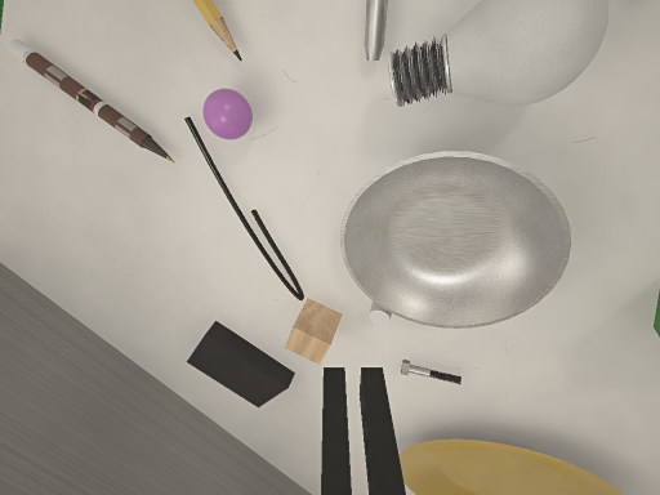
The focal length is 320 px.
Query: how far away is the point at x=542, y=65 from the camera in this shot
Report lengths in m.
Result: approx. 0.118 metres
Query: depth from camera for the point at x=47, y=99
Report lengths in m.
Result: approx. 0.267 metres
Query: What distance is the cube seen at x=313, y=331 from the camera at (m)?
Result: approx. 0.286 metres
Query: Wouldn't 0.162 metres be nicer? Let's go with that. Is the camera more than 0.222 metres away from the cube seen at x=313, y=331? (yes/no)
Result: yes
